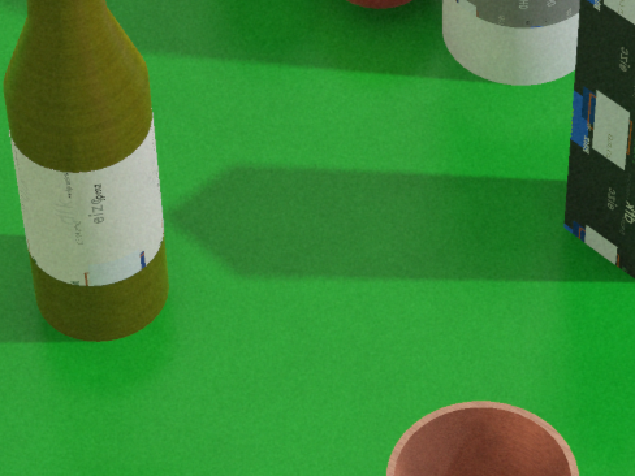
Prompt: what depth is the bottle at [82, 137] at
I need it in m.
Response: 1.139 metres

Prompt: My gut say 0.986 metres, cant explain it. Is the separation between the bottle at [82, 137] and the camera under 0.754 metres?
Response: No

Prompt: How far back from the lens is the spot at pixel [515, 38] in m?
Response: 1.312 metres

